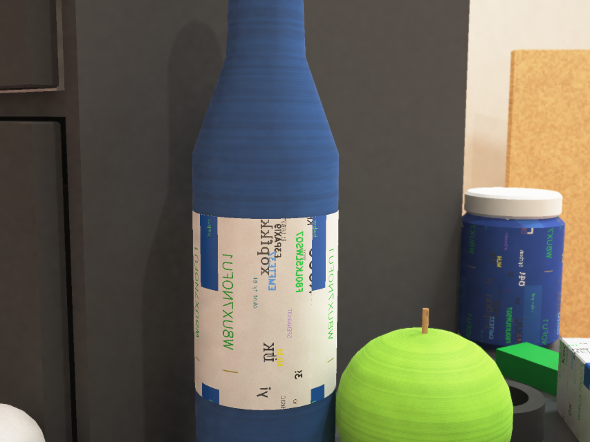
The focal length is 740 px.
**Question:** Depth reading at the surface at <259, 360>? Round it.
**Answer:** 28 centimeters.

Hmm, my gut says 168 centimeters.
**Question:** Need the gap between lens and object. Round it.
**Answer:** 28 centimeters.

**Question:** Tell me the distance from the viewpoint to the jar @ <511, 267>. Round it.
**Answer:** 47 centimeters.

